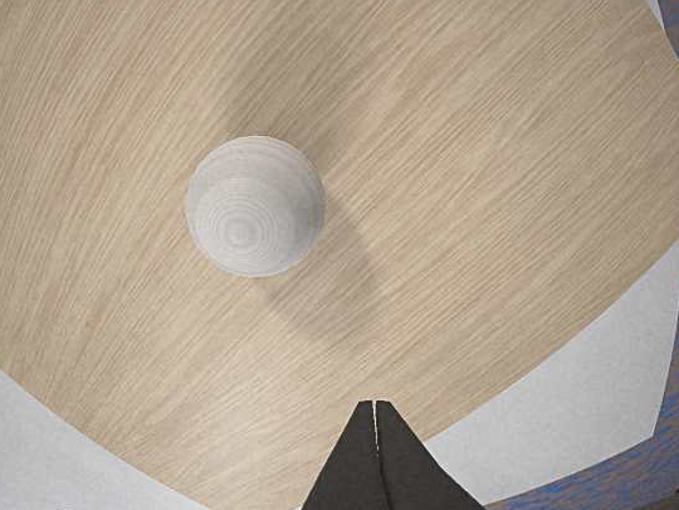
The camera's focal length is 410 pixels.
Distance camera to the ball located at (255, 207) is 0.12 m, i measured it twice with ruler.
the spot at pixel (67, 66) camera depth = 0.14 m
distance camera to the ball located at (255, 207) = 0.12 m
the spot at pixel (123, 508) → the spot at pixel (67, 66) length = 0.4 m
